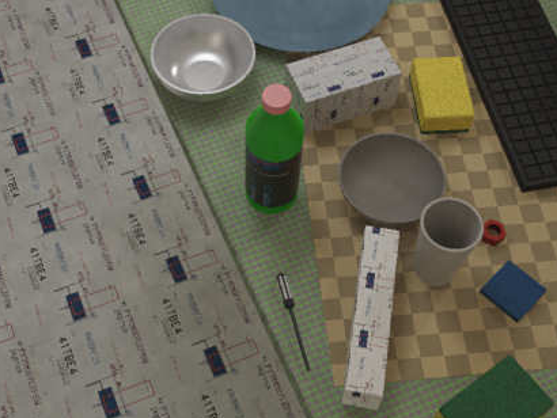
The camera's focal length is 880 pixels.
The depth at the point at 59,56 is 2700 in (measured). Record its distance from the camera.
It looks closer to 81.8 in, so I'd double-check that 2700 in.

